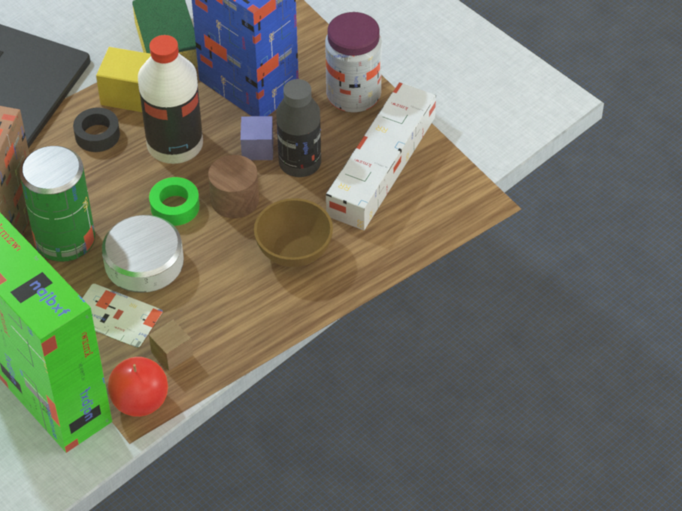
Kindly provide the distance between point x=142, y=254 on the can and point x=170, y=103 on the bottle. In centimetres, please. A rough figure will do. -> 17 cm
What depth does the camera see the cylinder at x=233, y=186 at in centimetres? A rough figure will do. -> 202 cm
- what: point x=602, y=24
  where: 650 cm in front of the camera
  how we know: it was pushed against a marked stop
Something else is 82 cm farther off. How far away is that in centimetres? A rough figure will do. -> 732 cm
